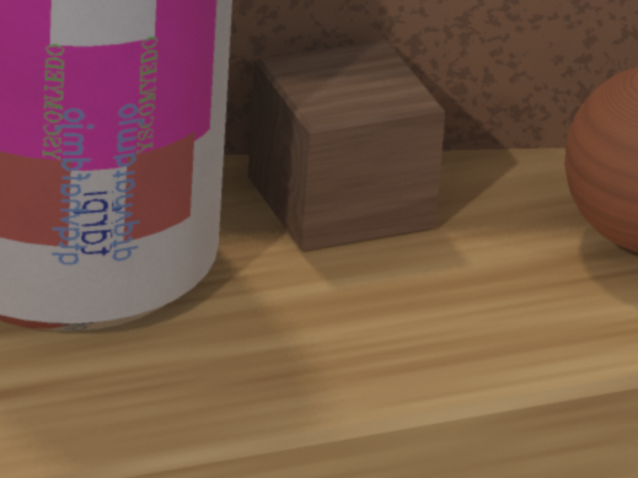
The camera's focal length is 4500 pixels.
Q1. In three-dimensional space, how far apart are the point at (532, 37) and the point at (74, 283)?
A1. Roughly 12.7 centimetres

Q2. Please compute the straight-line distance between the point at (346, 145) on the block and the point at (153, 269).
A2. Roughly 5.3 centimetres

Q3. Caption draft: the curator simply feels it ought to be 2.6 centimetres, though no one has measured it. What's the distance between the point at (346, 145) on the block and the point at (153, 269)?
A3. Roughly 5.3 centimetres

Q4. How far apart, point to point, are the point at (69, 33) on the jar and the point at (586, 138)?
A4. Roughly 12.3 centimetres

